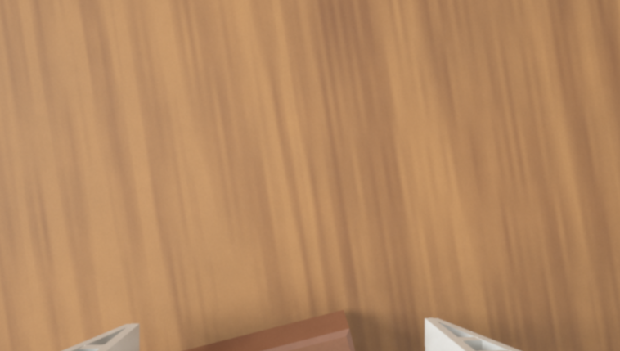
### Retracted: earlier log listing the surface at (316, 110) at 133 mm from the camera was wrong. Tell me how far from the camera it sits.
Around 149 mm.

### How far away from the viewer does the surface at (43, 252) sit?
Roughly 147 mm.

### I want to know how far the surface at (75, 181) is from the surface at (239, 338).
Straight line: 79 mm.

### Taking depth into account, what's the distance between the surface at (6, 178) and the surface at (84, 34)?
It's about 57 mm.

